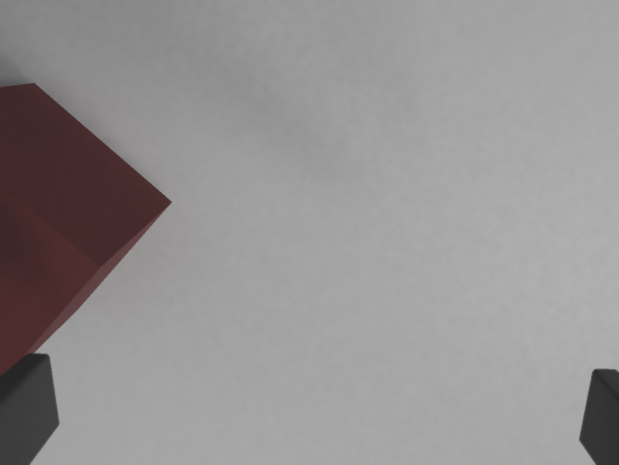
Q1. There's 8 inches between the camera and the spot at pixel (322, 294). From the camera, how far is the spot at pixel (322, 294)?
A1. 8 inches

